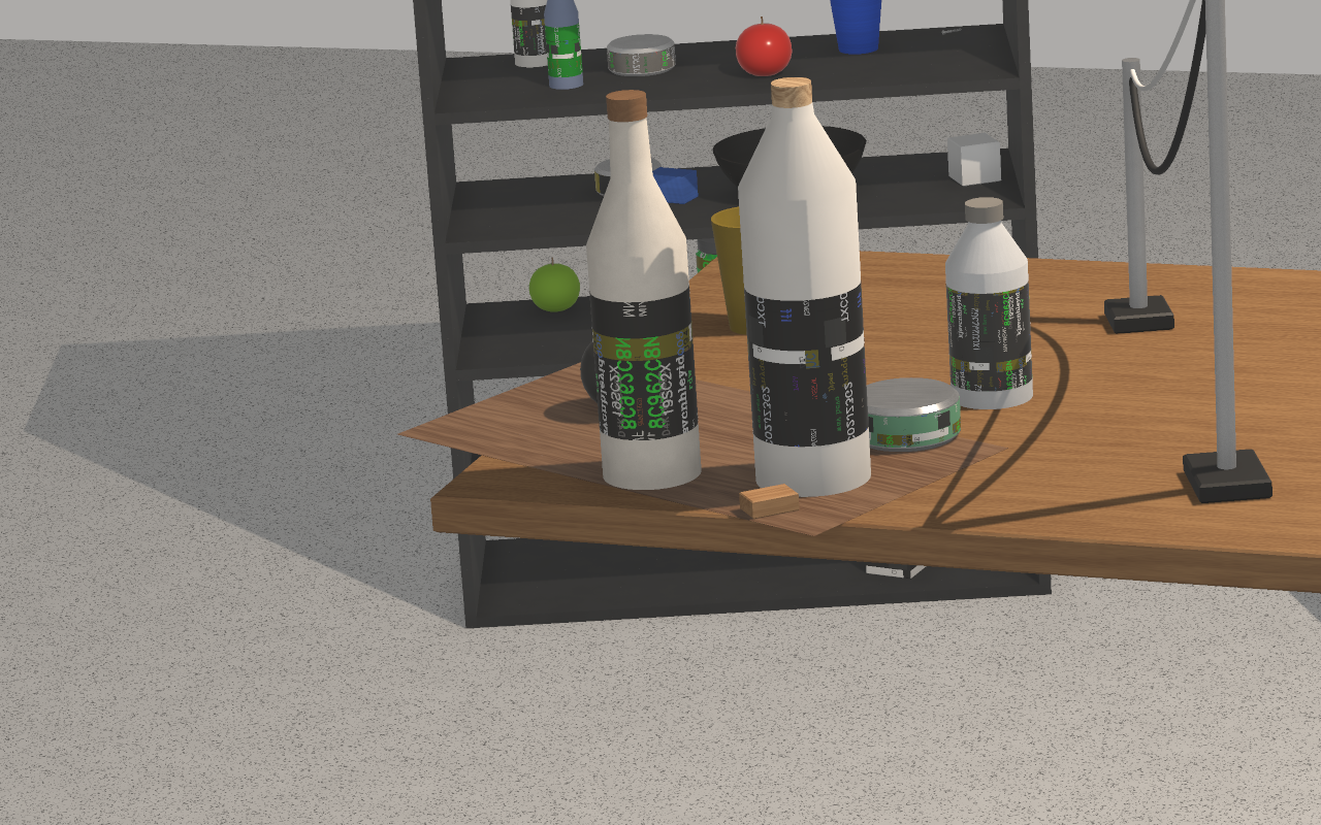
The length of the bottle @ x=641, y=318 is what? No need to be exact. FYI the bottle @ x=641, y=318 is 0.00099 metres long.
That 0.00099 metres doesn't fit this picture. I'd estimate 0.3 metres.
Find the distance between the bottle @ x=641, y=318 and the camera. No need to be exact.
3.3 metres
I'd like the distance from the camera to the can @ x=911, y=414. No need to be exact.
3.4 metres
